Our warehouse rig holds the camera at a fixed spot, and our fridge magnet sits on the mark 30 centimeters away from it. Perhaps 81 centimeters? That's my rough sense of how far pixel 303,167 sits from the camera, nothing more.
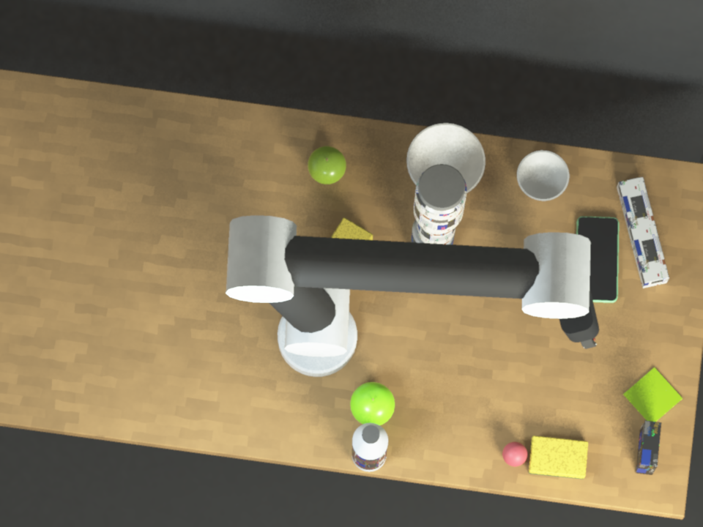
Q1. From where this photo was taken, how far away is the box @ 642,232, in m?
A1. 5.19 metres

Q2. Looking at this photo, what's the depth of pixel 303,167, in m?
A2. 5.25 metres

